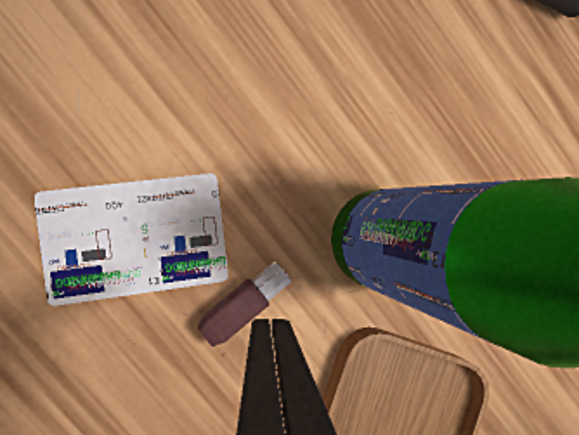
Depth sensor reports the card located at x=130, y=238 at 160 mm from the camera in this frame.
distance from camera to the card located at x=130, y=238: 160 mm
